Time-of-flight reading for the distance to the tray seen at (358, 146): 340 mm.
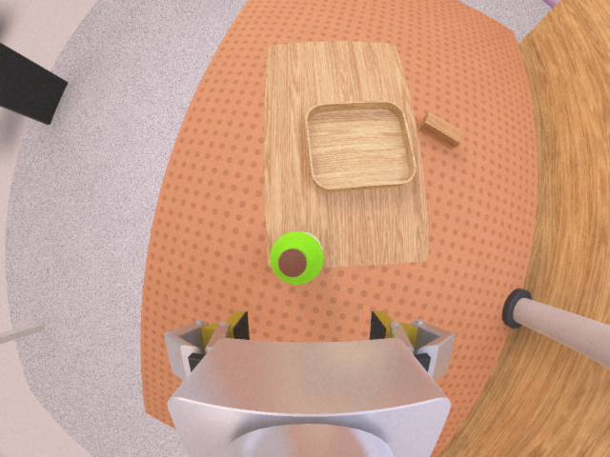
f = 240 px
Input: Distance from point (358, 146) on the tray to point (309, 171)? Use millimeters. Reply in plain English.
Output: A string stretched from point (358, 146) on the tray to point (309, 171) would measure 86 mm.
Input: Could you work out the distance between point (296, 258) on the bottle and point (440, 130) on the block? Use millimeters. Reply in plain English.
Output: The direct distance between point (296, 258) on the bottle and point (440, 130) on the block works out to 293 mm.
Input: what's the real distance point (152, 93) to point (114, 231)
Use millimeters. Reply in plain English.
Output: As the crow flies, point (152, 93) to point (114, 231) is 899 mm.
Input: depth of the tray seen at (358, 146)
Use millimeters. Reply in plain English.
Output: The camera sees the tray seen at (358, 146) at a depth of 340 mm.
